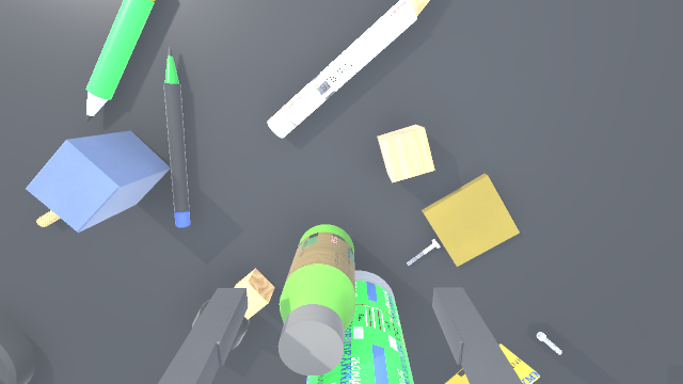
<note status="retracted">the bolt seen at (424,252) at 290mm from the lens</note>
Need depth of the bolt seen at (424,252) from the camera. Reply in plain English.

It's about 244mm away.

